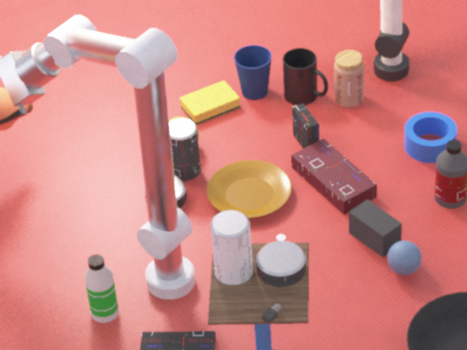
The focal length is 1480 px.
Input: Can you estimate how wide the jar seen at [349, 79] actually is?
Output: 0.06 metres.
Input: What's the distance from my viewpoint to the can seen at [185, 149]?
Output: 3.03 metres.
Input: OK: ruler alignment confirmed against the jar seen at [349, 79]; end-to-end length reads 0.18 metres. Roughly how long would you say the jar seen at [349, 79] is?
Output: 0.18 metres.
